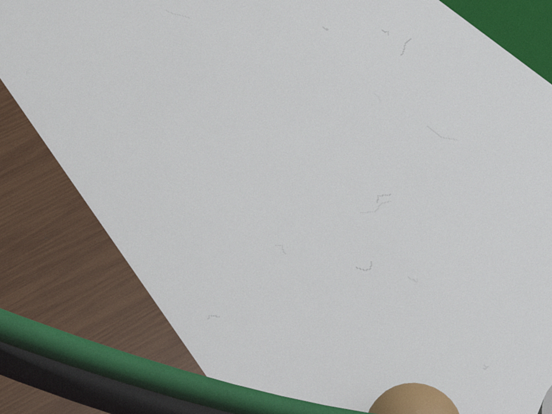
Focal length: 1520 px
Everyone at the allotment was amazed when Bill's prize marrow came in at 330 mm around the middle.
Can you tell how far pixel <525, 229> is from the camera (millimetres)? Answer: about 686 mm
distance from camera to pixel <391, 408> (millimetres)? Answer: about 598 mm
